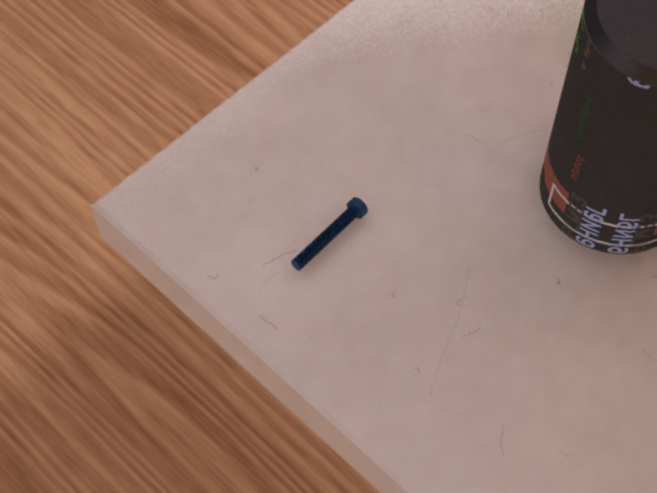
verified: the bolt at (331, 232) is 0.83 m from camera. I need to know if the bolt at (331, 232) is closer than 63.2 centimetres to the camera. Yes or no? No
